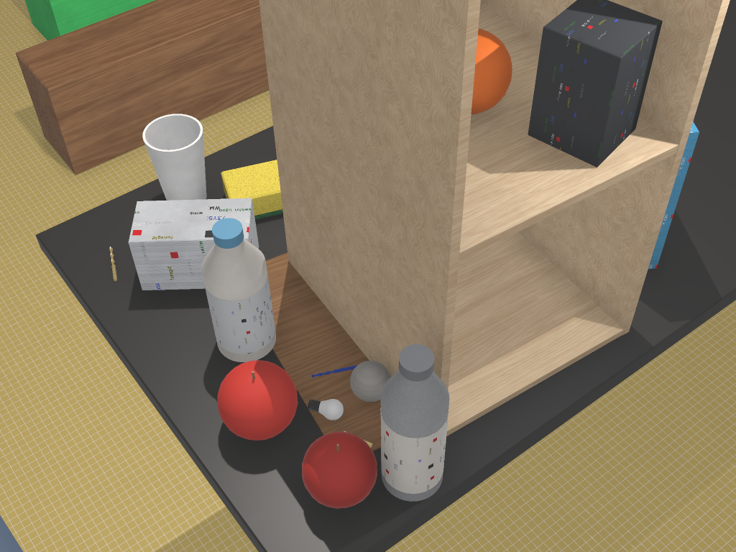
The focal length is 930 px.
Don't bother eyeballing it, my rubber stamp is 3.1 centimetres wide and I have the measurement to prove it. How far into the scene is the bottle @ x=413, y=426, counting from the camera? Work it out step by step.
True size ≈ 5.9 cm
Opposite edges: (381, 422), (447, 422)
Size in pixels = 447 − 381 = 66 px
Depth = focal length × true size ÷ size in pixels = 930 × 5.9 ÷ 66 = 83.1 cm
